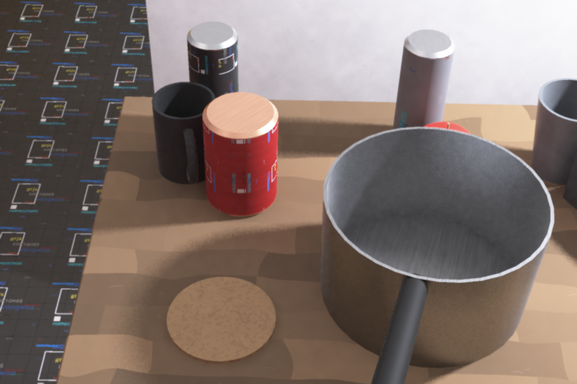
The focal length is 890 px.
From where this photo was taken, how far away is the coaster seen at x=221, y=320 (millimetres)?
about 808 mm

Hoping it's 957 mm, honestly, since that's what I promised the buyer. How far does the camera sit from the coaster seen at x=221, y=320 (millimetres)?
about 808 mm

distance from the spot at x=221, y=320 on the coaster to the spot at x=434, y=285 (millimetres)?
about 210 mm

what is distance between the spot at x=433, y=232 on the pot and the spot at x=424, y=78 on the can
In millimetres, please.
about 162 mm

